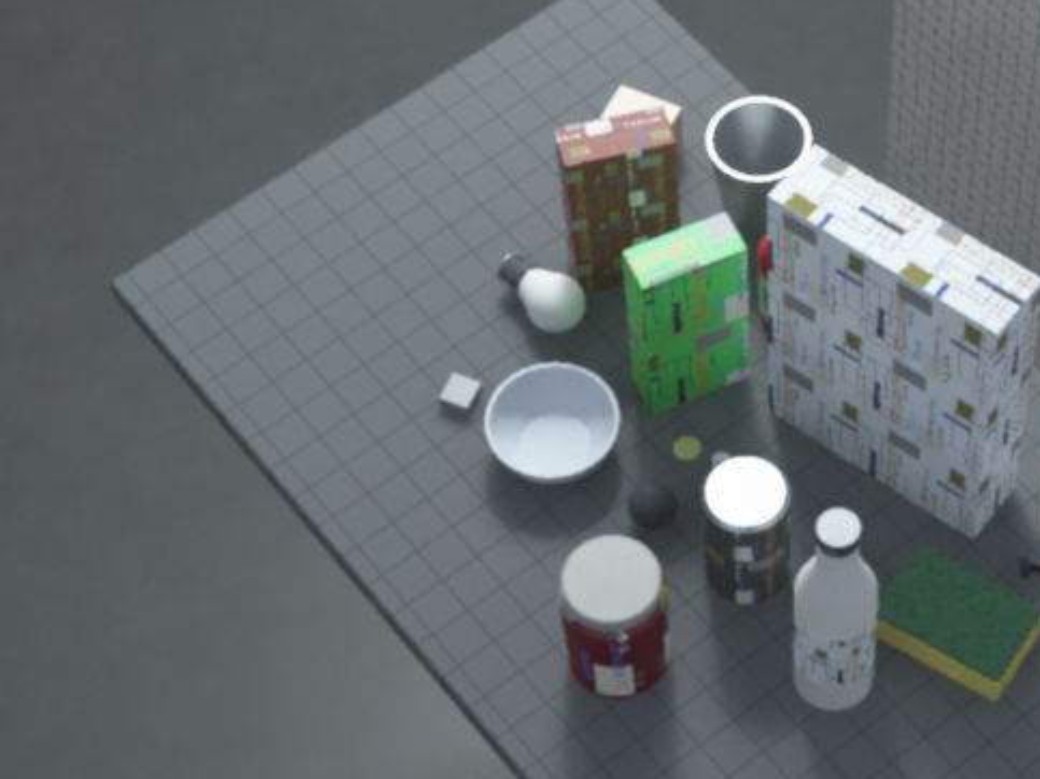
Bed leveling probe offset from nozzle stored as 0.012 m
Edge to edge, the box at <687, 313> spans 0.09 m.
